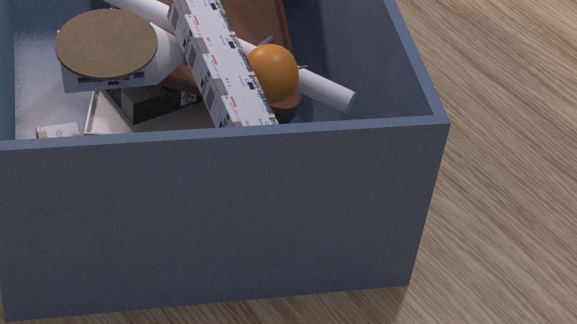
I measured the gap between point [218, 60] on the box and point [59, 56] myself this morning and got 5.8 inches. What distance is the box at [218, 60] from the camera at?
Roughly 38.6 inches
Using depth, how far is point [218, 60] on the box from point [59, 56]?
5.8 inches
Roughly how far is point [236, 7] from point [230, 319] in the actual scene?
Roughly 16.4 inches
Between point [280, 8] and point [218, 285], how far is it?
Roughly 16.5 inches
